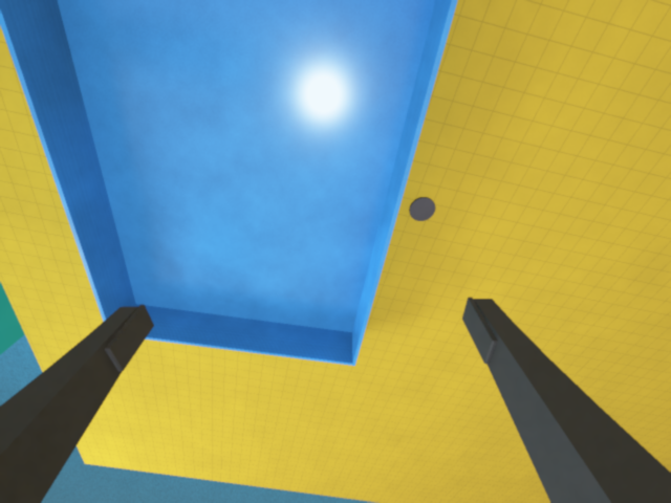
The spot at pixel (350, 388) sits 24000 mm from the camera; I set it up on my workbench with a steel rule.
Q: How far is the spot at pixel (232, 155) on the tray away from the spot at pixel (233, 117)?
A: It comes to 26 mm.
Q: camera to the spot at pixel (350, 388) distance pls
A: I think there's been a mix-up: it looks like 362 mm, not 24000 mm.
